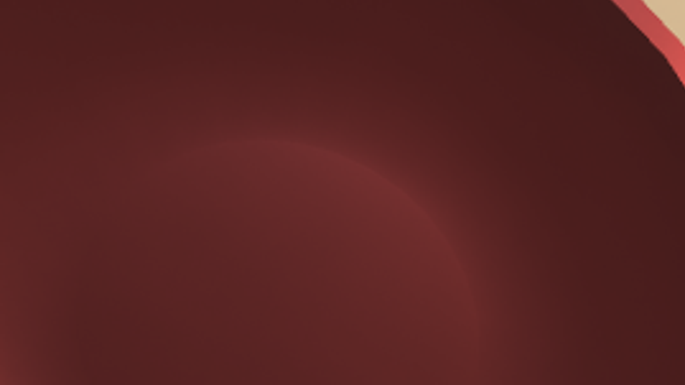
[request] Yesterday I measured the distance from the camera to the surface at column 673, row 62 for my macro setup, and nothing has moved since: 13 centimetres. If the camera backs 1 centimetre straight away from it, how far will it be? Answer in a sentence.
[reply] That comes to 14 centimetres.
